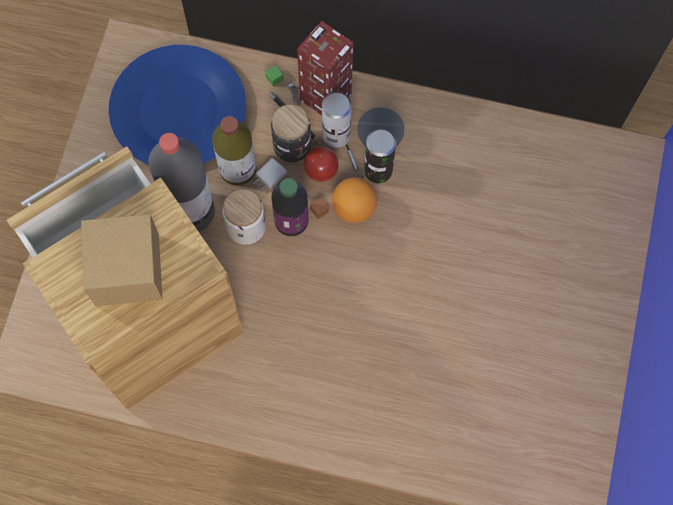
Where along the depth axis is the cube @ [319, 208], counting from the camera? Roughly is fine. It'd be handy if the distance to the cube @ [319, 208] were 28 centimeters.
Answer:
About 208 centimeters.
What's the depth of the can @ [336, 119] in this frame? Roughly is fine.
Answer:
About 203 centimeters.
